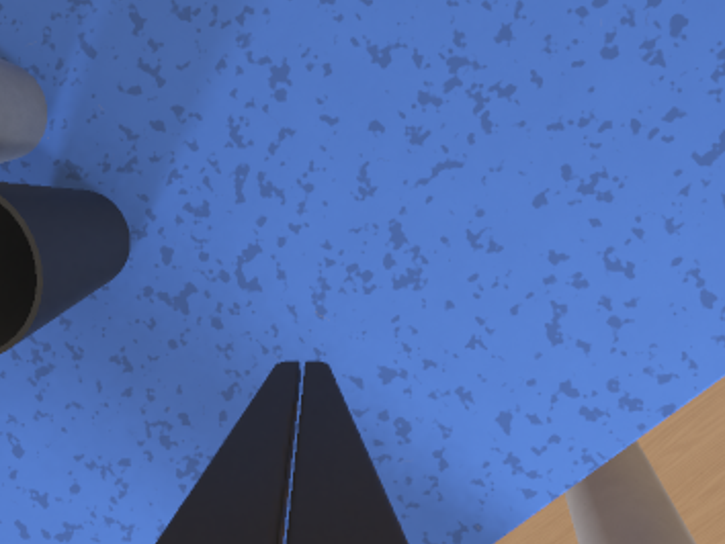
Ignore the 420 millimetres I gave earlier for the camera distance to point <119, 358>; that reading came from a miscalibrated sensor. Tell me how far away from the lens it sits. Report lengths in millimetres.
approx. 436 millimetres
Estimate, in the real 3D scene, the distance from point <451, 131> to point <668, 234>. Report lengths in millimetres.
approx. 128 millimetres
